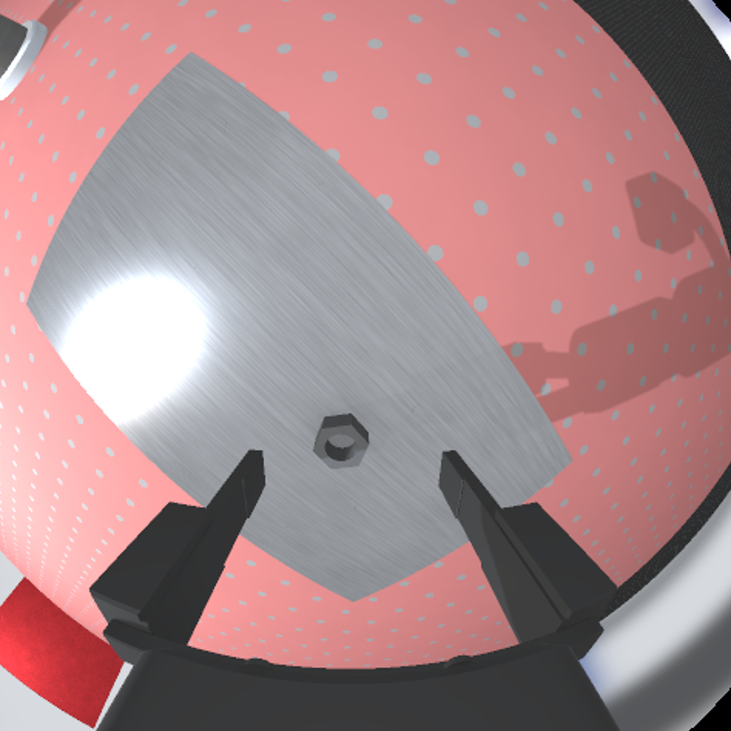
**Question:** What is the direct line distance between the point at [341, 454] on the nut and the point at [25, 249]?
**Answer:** 27.6 centimeters.

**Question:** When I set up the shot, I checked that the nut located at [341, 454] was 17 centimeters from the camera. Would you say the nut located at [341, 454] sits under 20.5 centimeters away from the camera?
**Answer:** Yes.

